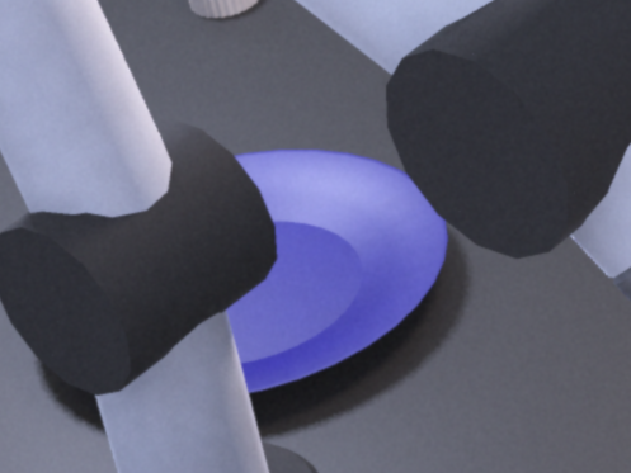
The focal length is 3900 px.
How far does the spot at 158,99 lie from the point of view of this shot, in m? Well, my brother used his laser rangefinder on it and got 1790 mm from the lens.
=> 1.79
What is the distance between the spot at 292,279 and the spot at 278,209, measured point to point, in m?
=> 0.05
